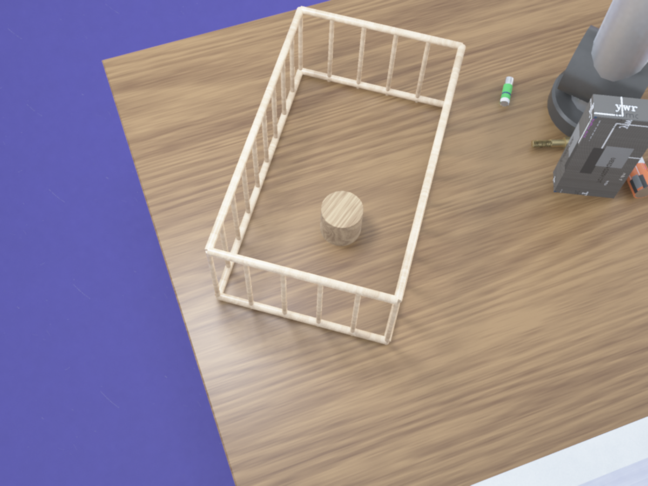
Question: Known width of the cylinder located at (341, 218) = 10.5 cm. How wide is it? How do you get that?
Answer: True size = 10.5 cm, as given
No estimate is needed, so the answer is 10.5 cm.
